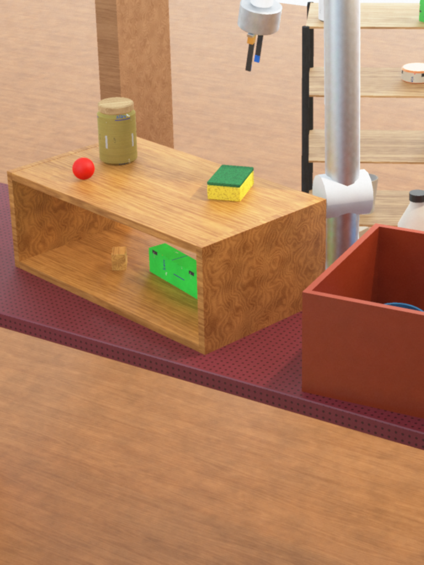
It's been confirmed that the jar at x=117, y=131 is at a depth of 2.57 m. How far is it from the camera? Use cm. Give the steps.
Depth ≈ 257.0 cm (your figure)
Answer: 257.0 cm
